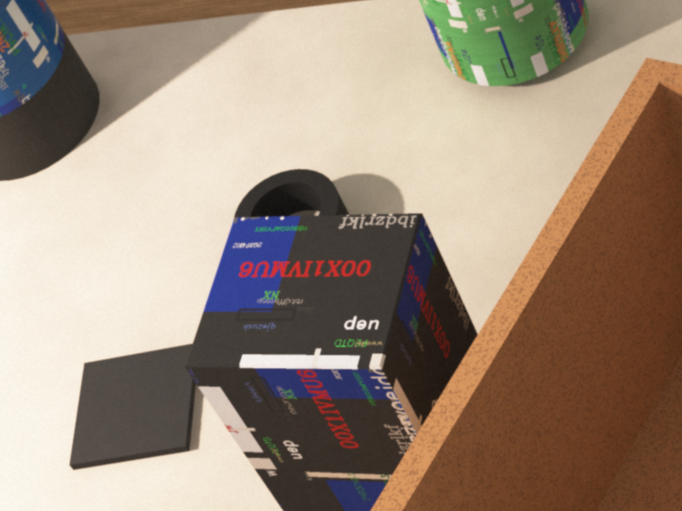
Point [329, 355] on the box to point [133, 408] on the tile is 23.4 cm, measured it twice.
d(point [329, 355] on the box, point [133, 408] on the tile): 23.4 cm
